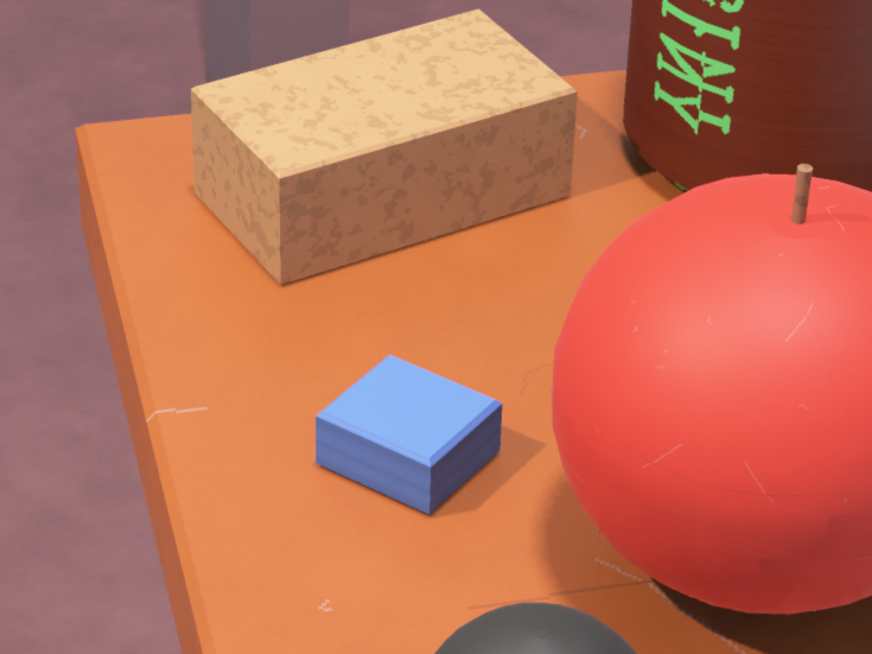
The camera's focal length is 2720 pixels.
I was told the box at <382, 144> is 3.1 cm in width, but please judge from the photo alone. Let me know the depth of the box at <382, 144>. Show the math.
Physical span ≈ 4.7 cm
Edge pixels: (358, 41), (414, 244)
Apparent span = sqrt((414 - 358)^2 + (244 - 41)^2) = 211 px
Depth = focal length * physical span / apparent span = 2720 * 4.7 / 211 = 60.6 cm
